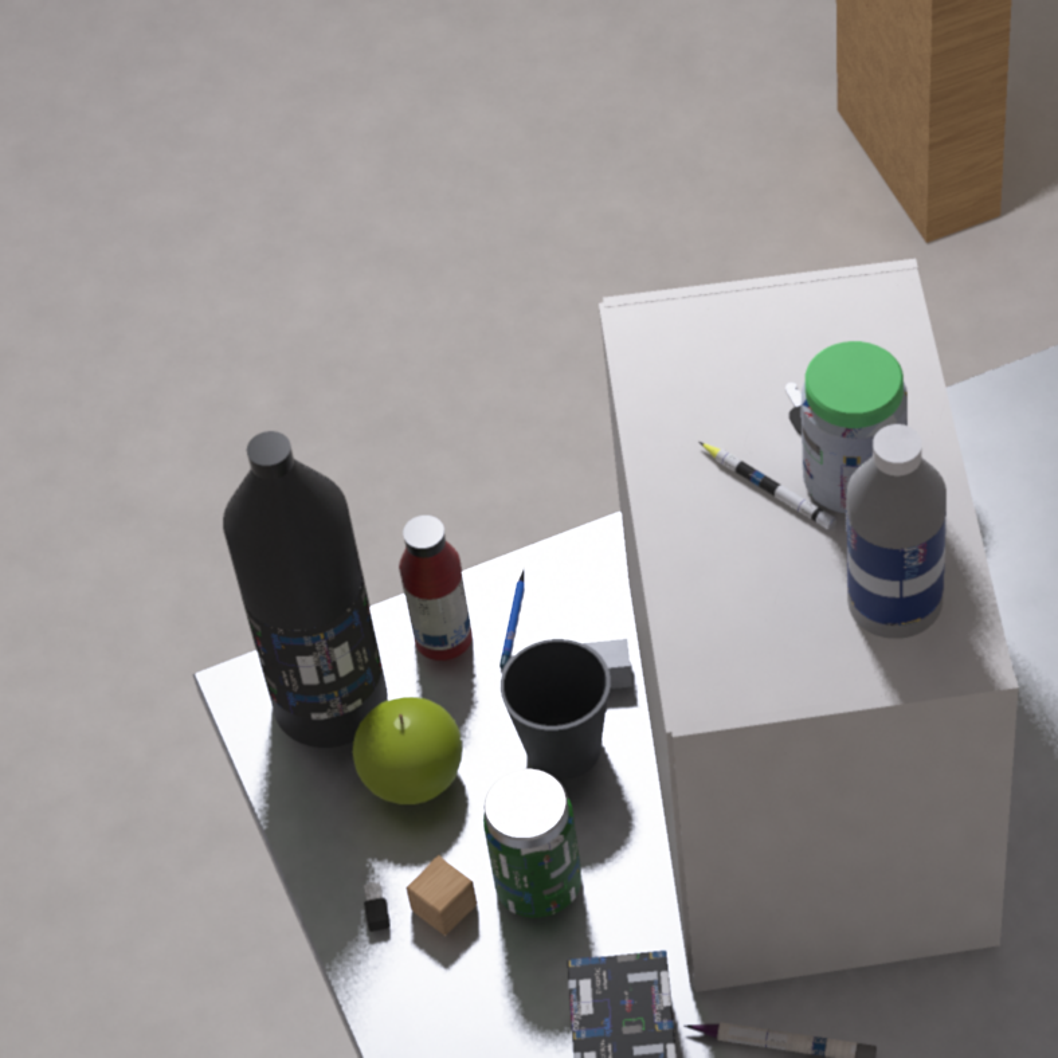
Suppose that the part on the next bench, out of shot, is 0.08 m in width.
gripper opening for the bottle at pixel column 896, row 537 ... 0.06 m
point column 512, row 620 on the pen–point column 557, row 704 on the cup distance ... 0.1 m
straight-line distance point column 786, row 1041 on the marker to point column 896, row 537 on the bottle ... 0.46 m
